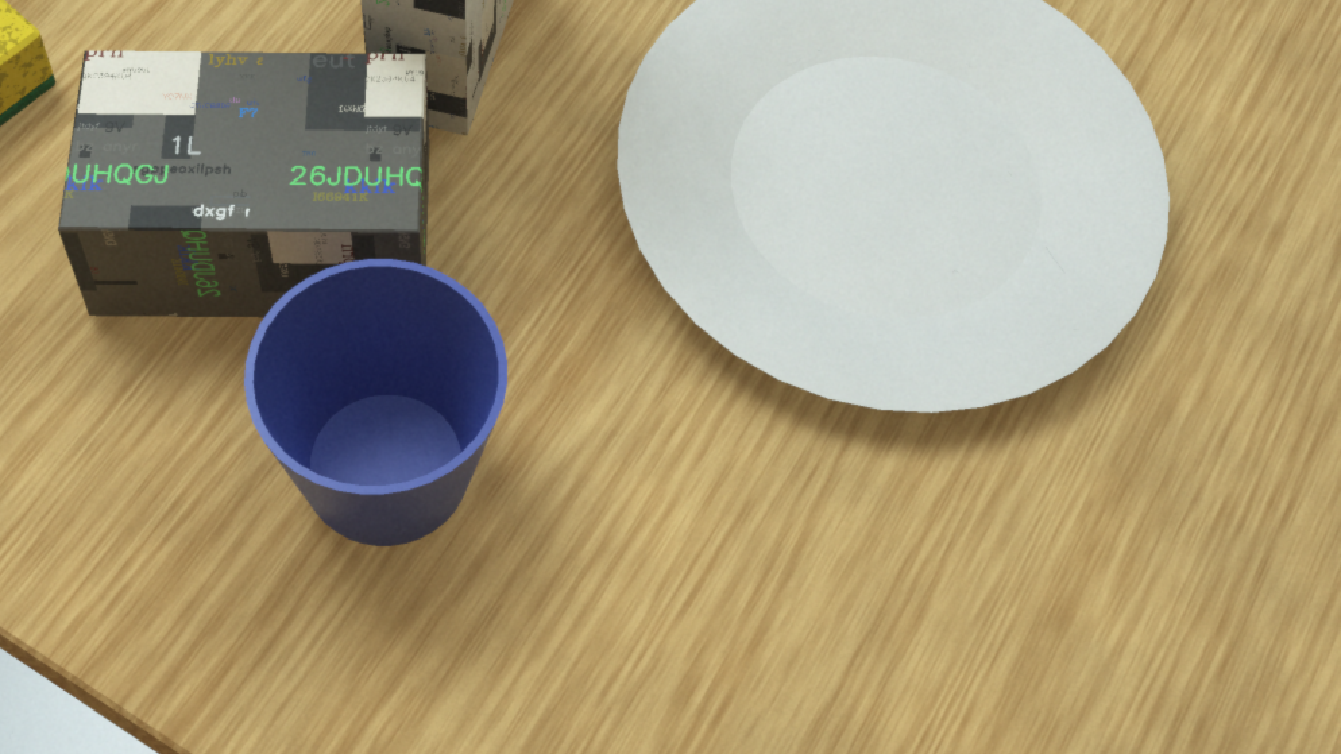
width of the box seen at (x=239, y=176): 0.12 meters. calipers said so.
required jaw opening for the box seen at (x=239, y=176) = 0.12 meters
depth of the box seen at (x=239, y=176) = 0.644 meters
